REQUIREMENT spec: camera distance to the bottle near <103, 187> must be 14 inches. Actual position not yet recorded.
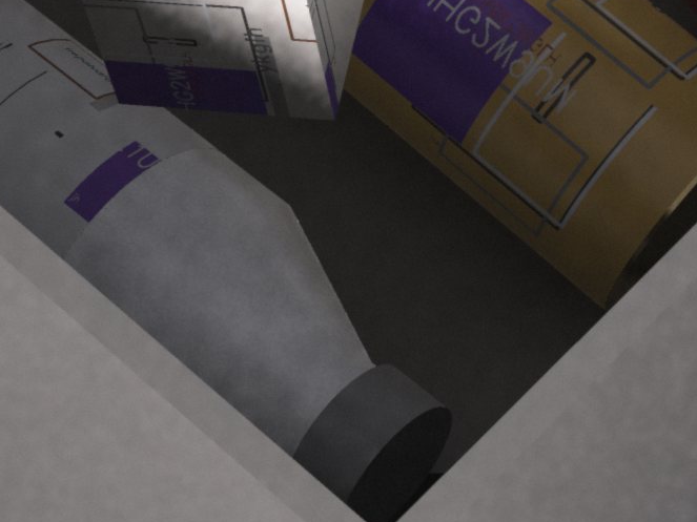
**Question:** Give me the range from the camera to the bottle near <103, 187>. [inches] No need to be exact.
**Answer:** around 18 inches

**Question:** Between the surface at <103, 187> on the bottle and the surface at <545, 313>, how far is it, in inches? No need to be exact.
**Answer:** around 4 inches

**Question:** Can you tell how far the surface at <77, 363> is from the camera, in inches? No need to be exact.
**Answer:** around 11 inches

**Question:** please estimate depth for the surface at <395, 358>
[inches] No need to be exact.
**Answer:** around 20 inches

